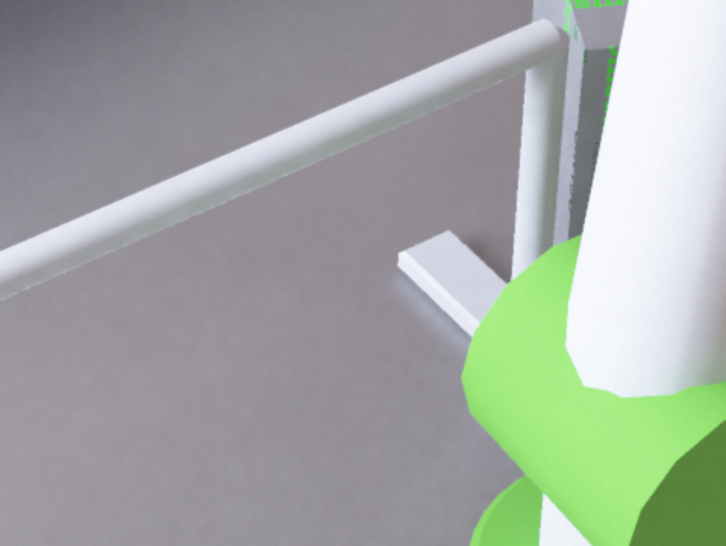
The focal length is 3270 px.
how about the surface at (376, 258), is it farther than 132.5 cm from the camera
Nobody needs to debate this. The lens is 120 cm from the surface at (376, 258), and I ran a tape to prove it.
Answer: No
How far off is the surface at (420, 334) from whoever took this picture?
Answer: 117.1 cm
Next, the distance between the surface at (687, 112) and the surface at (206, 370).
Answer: 30.2 cm
